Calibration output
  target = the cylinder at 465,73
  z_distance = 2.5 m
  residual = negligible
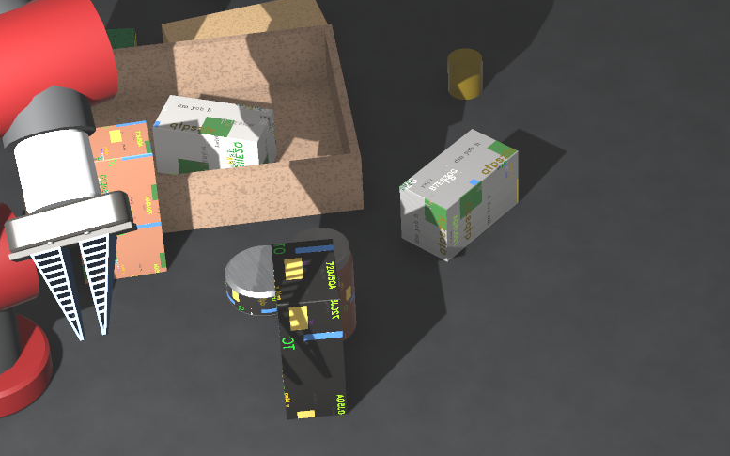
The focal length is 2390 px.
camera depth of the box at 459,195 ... 2.3 m
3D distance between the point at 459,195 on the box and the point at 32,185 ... 0.6 m
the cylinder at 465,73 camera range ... 2.5 m
